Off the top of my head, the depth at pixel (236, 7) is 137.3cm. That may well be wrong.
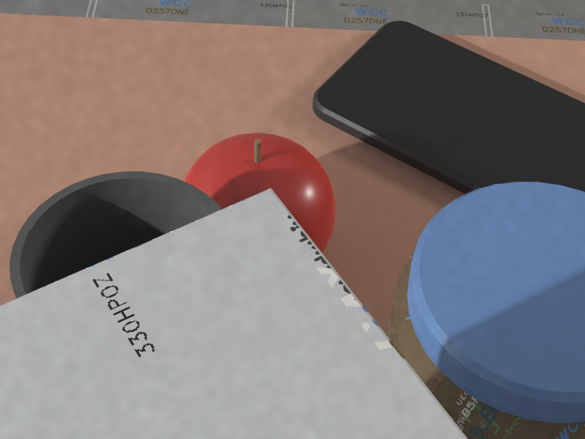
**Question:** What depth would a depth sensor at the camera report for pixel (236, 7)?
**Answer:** It's about 187cm away.

